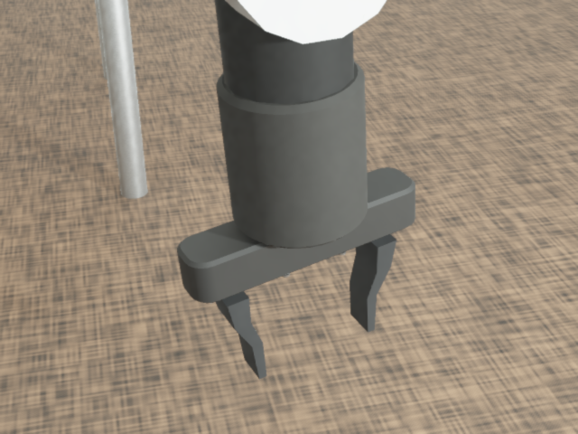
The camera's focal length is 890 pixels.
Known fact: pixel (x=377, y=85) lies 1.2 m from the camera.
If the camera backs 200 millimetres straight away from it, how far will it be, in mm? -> 1400 millimetres
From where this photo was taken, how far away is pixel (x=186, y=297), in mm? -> 754 millimetres
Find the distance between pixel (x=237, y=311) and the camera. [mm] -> 448 millimetres
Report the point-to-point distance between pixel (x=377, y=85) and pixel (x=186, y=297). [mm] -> 549 millimetres
